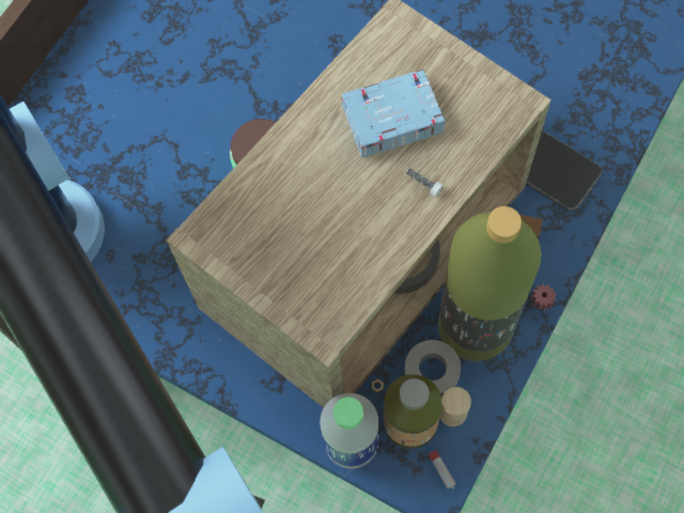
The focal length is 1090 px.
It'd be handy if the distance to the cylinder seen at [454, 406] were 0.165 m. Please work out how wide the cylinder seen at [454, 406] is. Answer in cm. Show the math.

Distance ≈ 118.7 cm
Opposite edges: (443, 405), (469, 408)
Size in pixels = sqrt((469 - 443)^2 + (408 - 405)^2) = 26 px
True size = distance * size in pixels / focal length = 118.7 * 26 / 1090 = 2.8 cm
